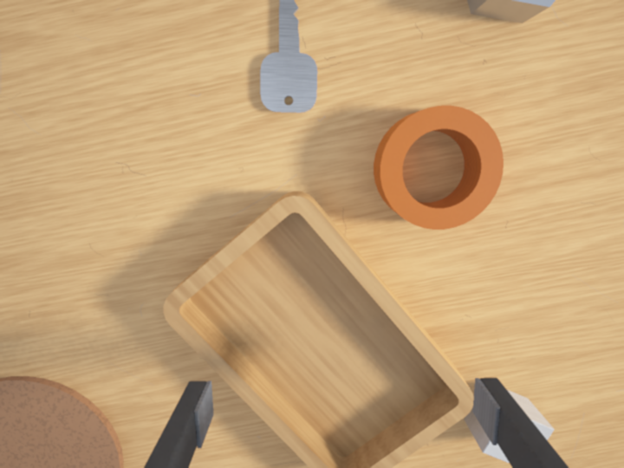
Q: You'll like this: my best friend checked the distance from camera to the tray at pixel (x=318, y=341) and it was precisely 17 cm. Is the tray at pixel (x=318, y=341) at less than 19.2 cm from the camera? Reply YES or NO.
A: YES
